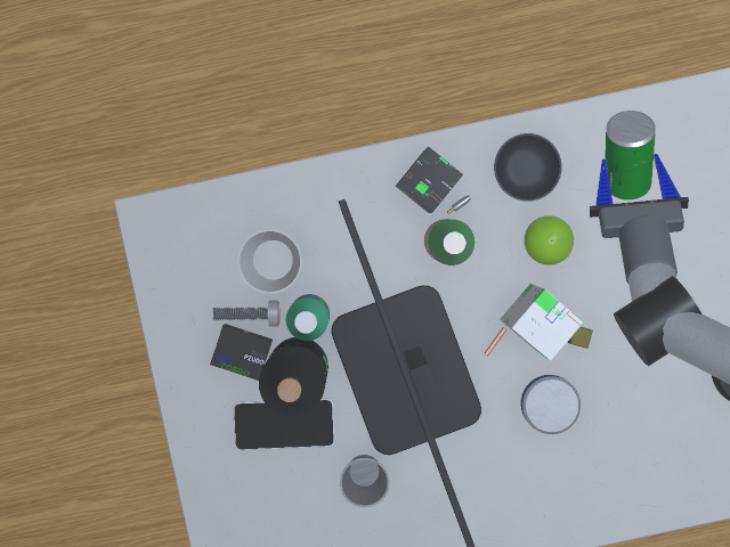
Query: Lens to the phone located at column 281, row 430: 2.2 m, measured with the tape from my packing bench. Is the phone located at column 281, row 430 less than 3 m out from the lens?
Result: yes
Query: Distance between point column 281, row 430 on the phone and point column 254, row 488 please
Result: 0.1 m
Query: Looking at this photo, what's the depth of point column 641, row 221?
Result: 2 m
